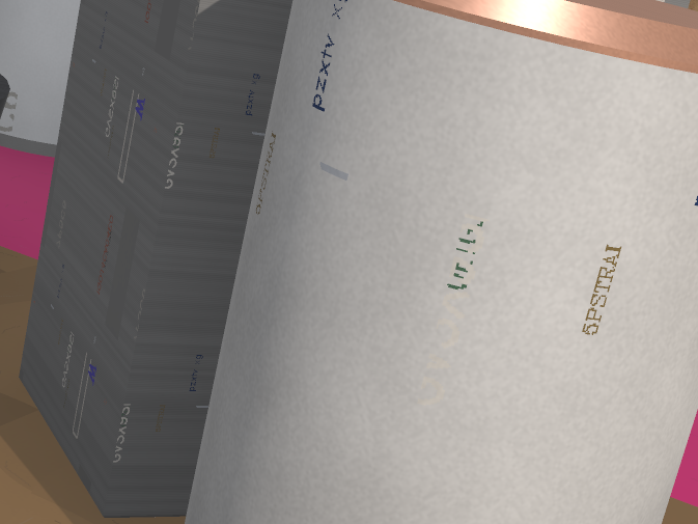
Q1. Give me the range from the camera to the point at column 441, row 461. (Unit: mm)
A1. 188 millimetres

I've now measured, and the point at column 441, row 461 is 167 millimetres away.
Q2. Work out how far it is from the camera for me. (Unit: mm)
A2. 167 millimetres

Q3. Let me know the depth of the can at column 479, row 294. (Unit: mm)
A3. 162 millimetres

